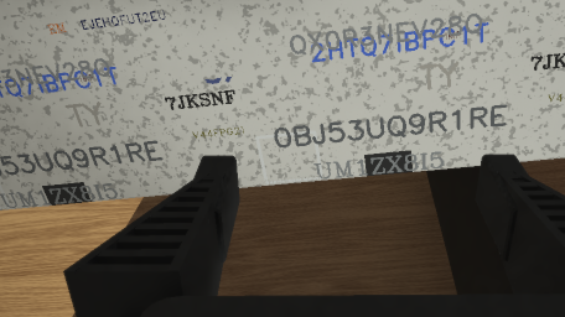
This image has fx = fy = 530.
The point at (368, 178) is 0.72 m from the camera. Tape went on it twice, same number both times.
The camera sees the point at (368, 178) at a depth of 0.72 m.
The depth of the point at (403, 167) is 0.24 m.
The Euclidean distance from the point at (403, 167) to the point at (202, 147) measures 0.092 m.
